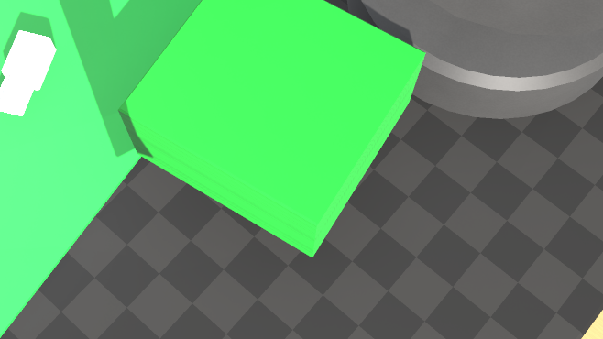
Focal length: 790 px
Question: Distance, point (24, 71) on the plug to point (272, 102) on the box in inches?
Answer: 4.7 in

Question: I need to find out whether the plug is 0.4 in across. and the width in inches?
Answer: 0.7 in

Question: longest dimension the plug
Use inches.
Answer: 1.5 in

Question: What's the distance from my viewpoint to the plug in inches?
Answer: 13.8 in

